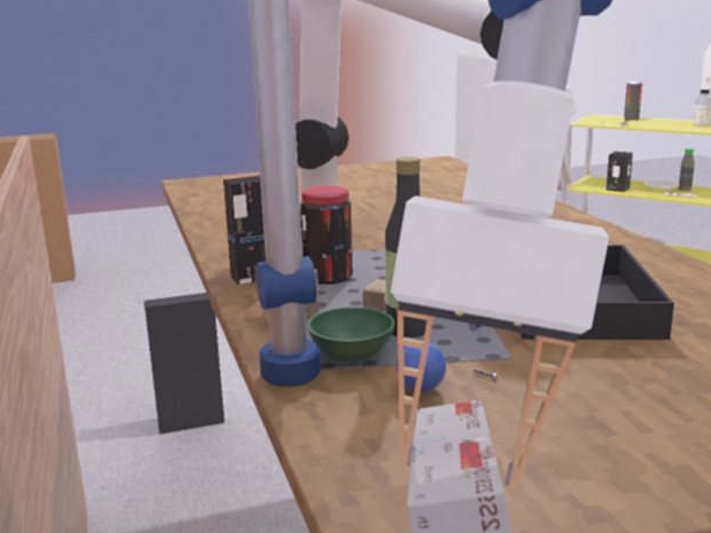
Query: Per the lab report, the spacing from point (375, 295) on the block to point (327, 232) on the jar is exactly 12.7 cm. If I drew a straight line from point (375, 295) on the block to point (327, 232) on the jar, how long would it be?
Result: 12.7 cm
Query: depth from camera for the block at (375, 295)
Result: 102.4 cm
